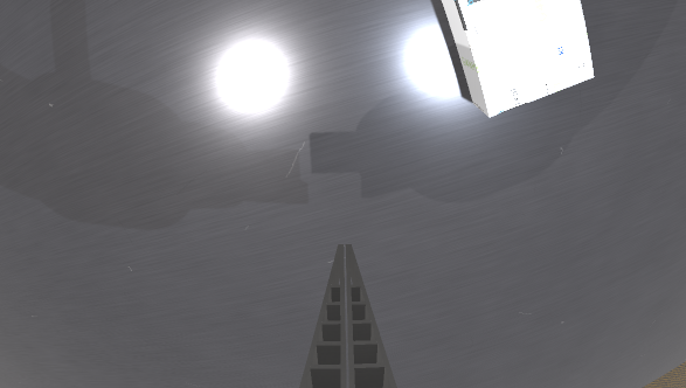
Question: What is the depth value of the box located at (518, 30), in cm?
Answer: The box located at (518, 30) sits about 14.6 centimetres away.

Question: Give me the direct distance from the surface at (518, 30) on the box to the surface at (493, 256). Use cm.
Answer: That's roughly 14.3 centimetres.

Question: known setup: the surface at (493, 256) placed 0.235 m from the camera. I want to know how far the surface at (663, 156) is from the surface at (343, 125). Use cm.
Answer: 22.3 centimetres

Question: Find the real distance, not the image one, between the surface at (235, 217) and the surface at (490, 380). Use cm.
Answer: I get 26.6 centimetres.

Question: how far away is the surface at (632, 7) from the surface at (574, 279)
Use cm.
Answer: 19.4 centimetres

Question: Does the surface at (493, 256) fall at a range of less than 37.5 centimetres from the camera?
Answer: yep

